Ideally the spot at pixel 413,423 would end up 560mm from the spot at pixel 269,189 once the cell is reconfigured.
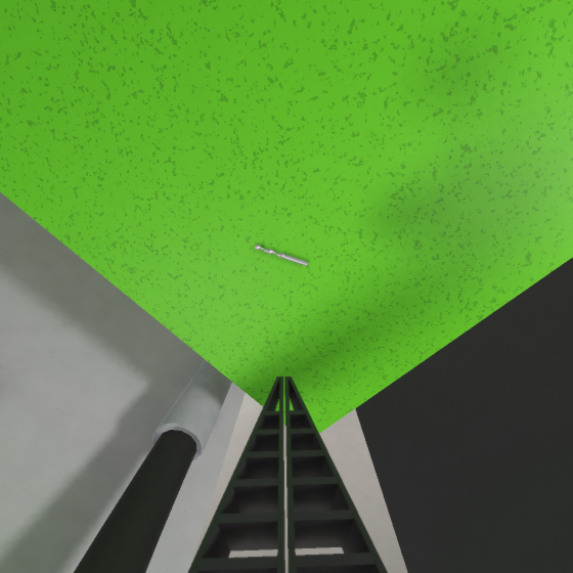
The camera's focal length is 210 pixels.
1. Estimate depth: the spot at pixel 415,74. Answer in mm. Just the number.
220
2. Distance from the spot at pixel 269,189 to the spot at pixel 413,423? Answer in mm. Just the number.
604
